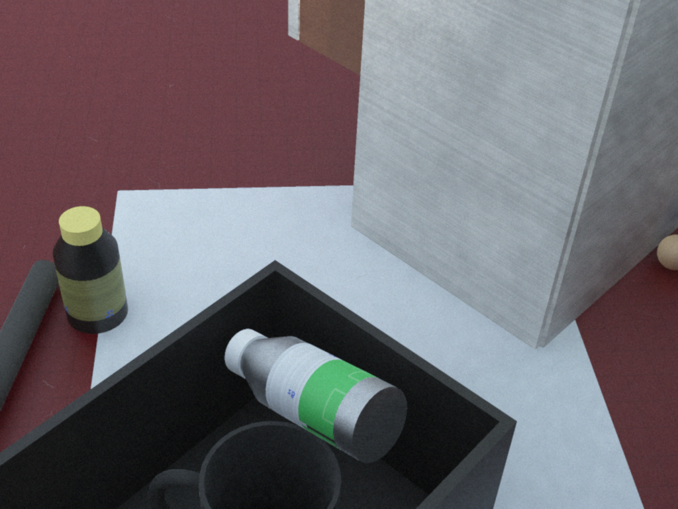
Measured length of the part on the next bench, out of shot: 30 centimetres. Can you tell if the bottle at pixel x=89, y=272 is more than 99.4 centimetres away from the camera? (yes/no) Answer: No.
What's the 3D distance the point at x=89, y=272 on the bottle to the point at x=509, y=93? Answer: About 33.5 centimetres.
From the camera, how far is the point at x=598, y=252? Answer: I'd estimate 73.9 centimetres.
